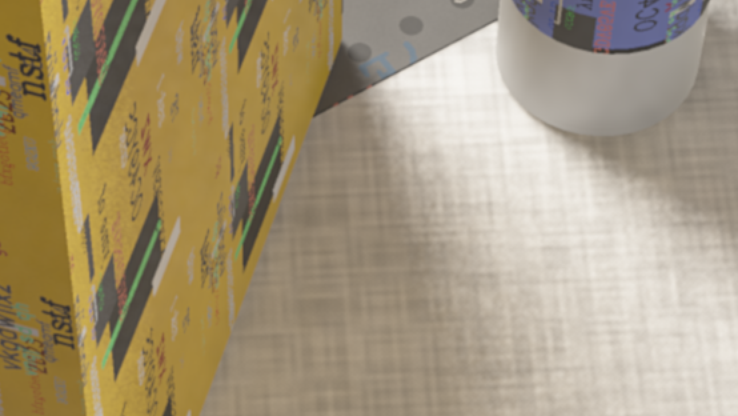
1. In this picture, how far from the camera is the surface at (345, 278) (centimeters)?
85.2
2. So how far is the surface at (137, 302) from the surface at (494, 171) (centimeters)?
19.1
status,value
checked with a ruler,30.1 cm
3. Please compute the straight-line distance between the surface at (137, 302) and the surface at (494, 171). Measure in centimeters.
30.1
